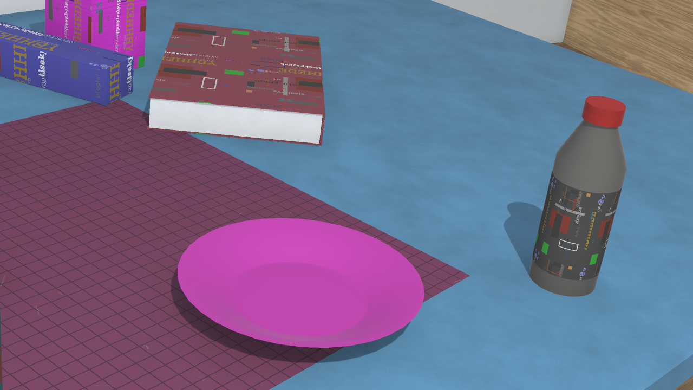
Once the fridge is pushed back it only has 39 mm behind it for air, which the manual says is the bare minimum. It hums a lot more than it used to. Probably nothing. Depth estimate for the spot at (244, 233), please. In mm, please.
779 mm or so.
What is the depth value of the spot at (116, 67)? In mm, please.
The camera is 1018 mm from the spot at (116, 67).
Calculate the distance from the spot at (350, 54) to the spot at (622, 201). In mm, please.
I'd say 438 mm.
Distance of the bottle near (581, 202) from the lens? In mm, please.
It's roughly 755 mm from the lens.
